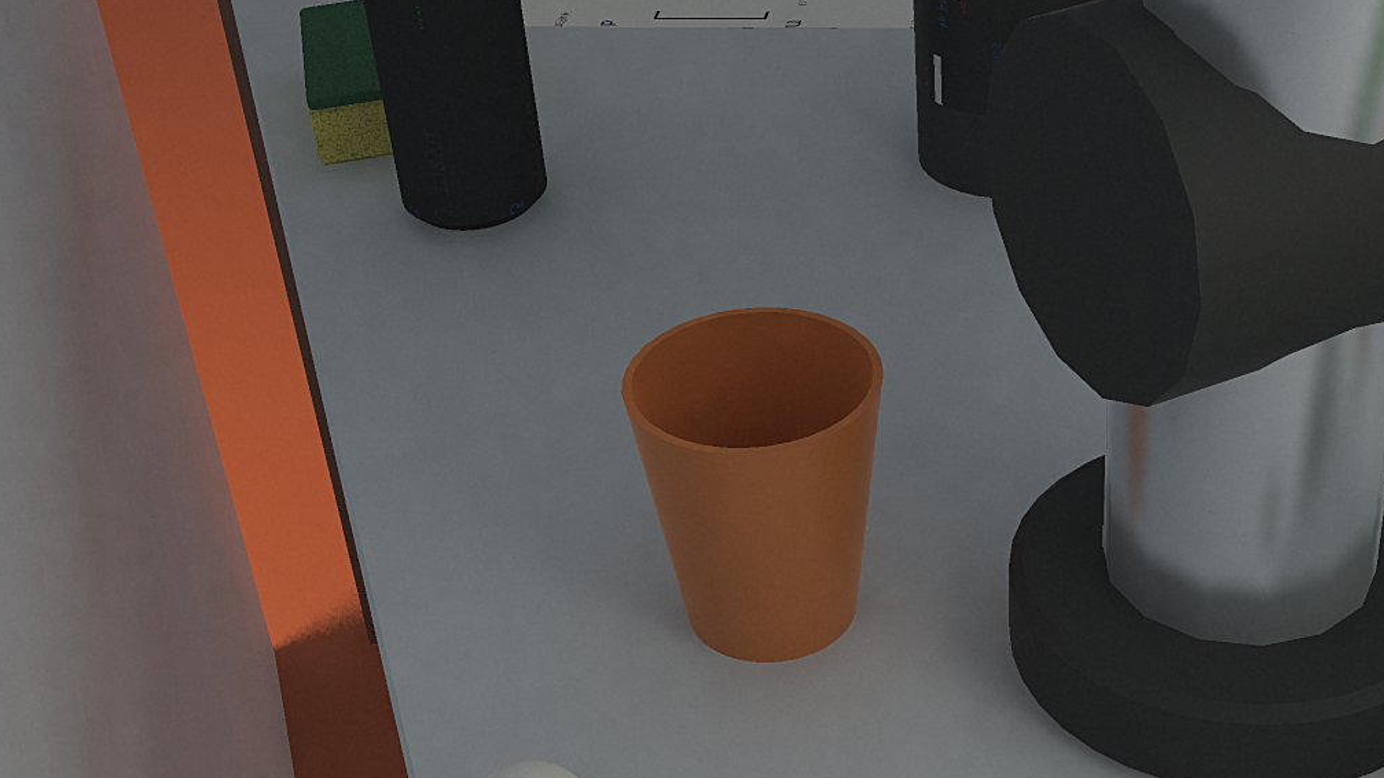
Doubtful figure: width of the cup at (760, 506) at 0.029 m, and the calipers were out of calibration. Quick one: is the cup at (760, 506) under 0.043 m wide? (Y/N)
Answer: N
